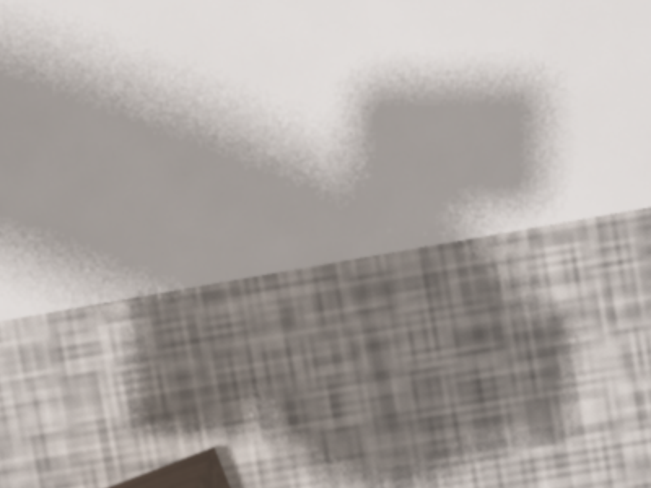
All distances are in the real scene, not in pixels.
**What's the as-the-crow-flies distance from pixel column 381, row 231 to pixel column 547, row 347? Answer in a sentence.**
The distance is about 6.5 cm.

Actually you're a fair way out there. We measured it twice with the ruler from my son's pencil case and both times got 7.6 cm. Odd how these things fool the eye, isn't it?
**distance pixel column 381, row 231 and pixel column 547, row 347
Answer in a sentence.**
No need to estimate: it's 7.6 cm.

